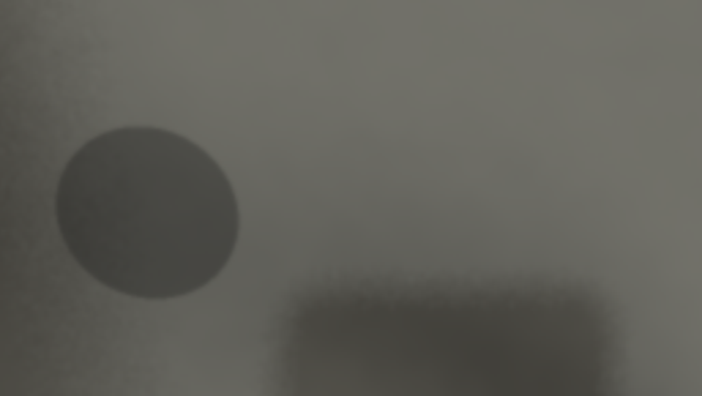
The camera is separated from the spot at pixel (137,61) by 0.123 m.
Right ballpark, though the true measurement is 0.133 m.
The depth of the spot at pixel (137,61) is 0.133 m.
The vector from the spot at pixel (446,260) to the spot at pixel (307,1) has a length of 0.035 m.
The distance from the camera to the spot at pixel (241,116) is 0.133 m.
